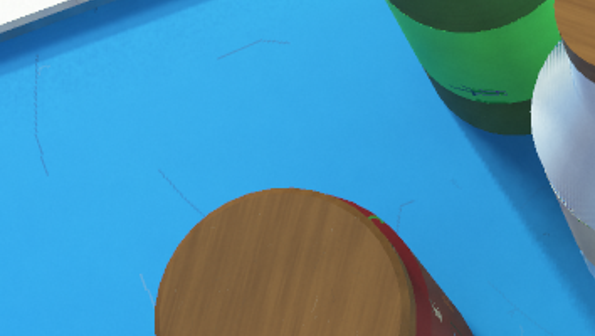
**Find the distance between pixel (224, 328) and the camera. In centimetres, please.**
Roughly 61.6cm

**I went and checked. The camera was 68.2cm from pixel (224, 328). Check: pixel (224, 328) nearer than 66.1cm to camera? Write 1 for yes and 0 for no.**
0

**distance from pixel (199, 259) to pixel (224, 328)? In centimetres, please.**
Roughly 2.2cm

